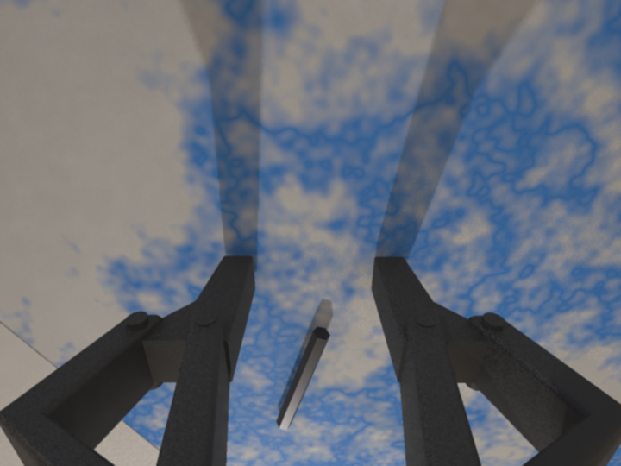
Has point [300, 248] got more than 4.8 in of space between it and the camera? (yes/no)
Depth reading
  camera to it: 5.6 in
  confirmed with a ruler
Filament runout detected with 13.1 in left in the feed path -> Yes.
